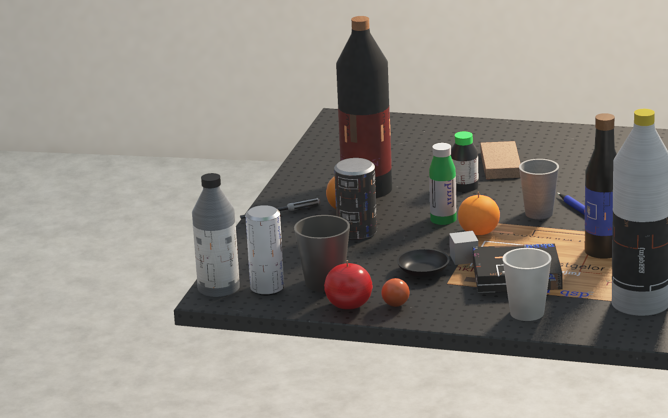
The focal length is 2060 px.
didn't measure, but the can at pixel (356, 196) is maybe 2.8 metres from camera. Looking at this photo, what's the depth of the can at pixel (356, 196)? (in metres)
About 3.36 metres from the camera.
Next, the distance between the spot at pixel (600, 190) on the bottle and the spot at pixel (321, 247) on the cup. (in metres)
I get 0.45 metres.
